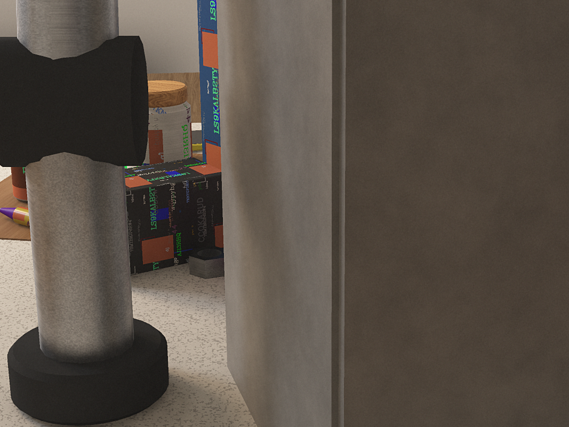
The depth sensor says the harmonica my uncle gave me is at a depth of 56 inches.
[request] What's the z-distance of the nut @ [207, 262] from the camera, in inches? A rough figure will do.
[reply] 38 inches
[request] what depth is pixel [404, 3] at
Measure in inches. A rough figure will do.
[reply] 19 inches
